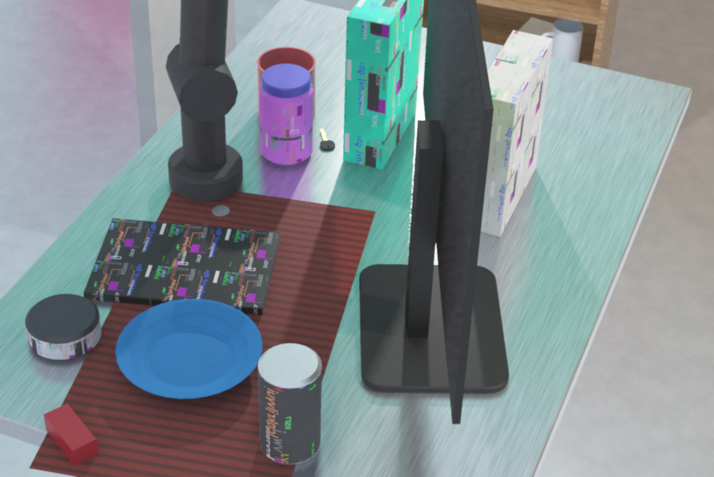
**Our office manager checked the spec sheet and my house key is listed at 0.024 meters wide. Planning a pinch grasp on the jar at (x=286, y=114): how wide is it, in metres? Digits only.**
0.07

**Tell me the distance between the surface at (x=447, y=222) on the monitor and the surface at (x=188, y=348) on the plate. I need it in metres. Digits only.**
0.38

